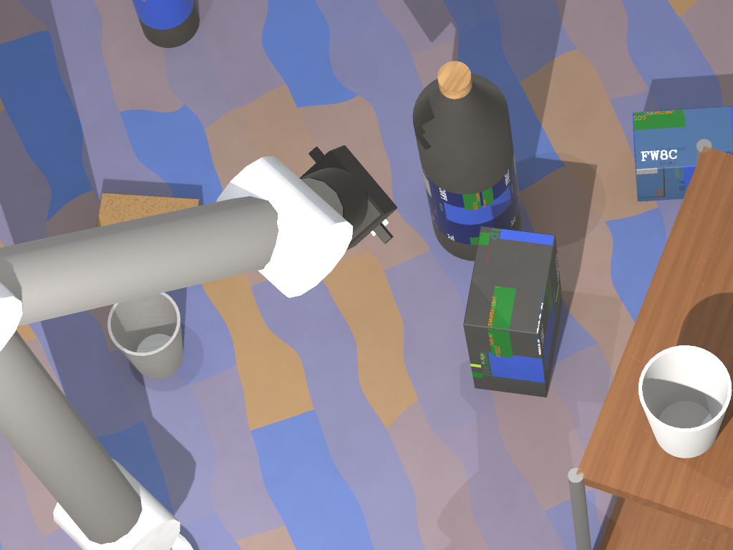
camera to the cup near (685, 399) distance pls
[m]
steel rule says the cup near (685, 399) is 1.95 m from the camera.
1.95

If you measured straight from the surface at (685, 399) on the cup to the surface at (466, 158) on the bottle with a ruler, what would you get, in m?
0.25

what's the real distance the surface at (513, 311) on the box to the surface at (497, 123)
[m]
0.13

